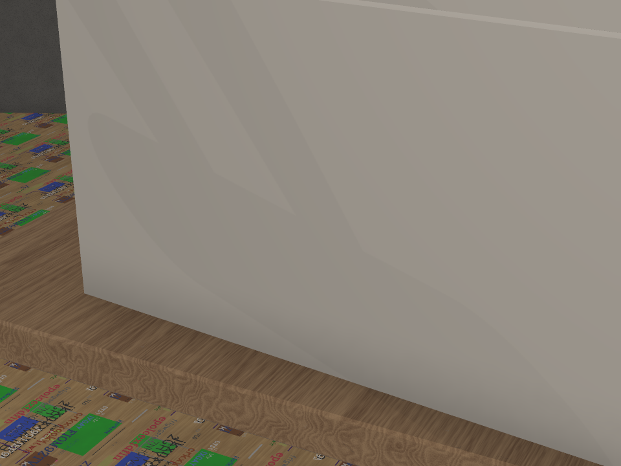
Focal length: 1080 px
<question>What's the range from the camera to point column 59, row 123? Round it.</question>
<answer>346 centimeters</answer>
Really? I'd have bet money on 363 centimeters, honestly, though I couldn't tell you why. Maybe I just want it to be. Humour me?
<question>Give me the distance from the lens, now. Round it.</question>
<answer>346 centimeters</answer>
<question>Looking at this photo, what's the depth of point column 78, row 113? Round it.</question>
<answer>68 centimeters</answer>
